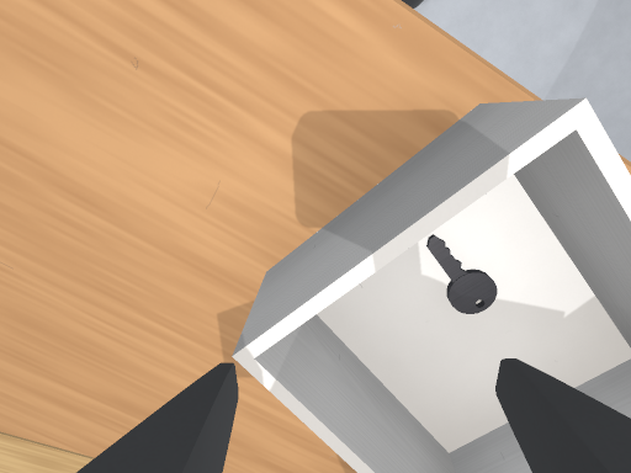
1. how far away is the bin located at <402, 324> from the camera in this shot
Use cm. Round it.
16
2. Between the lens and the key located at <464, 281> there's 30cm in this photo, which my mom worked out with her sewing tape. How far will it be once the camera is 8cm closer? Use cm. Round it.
22
